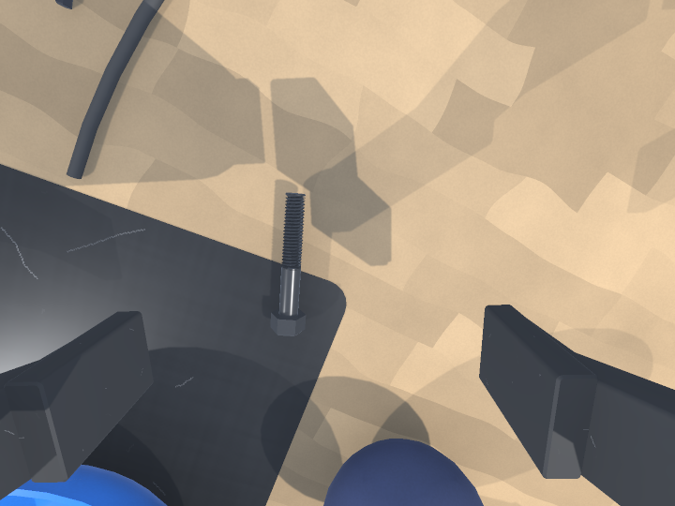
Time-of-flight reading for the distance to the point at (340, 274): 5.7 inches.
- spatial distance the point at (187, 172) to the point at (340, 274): 2.9 inches
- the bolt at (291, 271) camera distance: 5.2 inches
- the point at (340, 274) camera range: 5.7 inches
